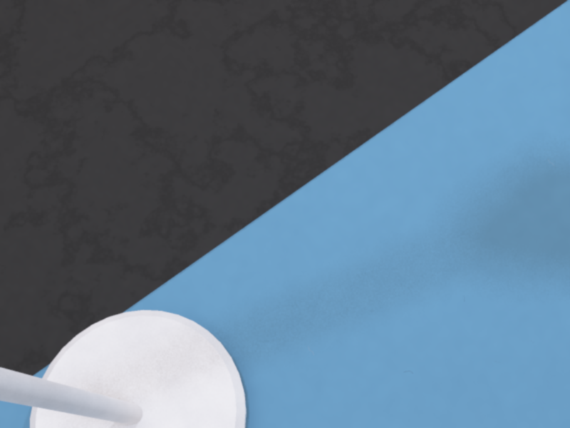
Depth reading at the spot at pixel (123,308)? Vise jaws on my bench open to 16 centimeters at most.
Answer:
~130.7 centimeters.
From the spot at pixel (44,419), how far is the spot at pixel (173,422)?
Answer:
~7.4 centimeters.
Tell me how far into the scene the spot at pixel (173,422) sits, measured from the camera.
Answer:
~38.8 centimeters.
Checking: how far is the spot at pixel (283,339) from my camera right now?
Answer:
~42.6 centimeters.
